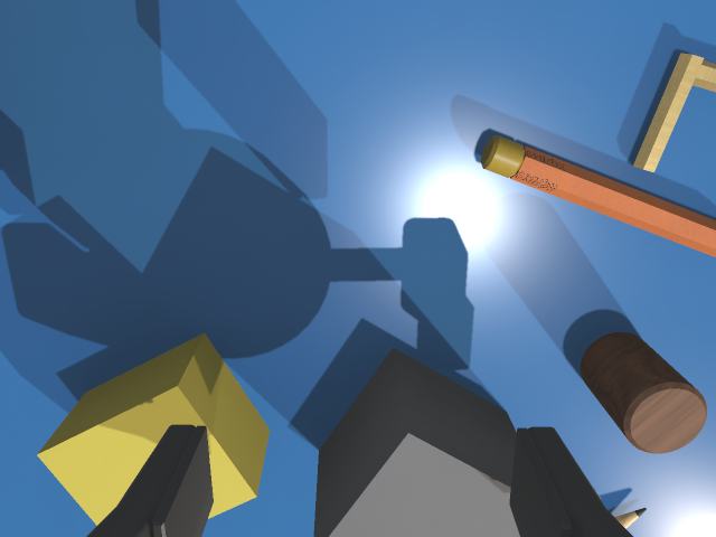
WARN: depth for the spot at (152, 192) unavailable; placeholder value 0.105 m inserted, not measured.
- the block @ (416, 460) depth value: 0.146 m
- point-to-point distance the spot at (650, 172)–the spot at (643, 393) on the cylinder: 0.063 m
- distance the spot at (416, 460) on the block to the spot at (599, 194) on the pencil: 0.088 m
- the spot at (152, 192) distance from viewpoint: 0.168 m
